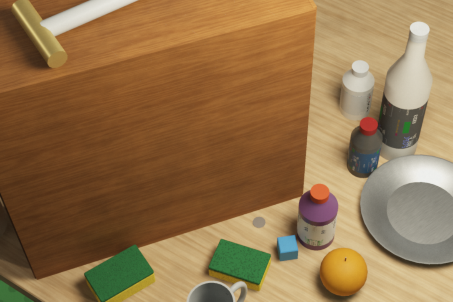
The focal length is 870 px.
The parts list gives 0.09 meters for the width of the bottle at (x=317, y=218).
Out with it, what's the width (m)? 0.09 meters
